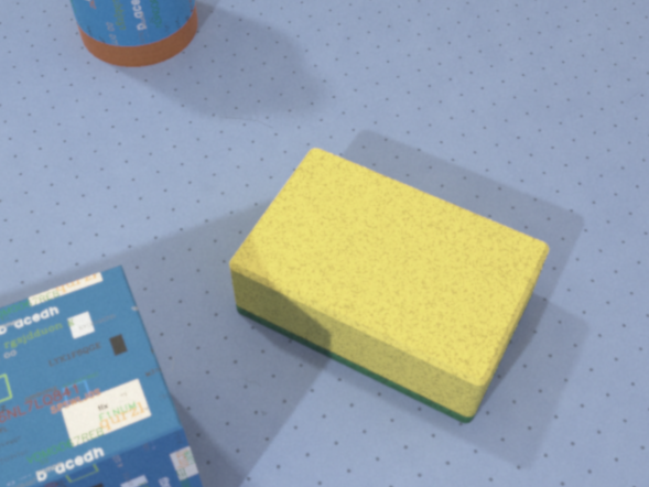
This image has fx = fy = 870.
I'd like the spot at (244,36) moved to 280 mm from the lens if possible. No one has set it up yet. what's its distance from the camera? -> That's 478 mm.
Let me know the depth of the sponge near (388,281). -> It's about 344 mm away.
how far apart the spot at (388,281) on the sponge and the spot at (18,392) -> roughly 147 mm
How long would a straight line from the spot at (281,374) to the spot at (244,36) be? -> Straight line: 205 mm.
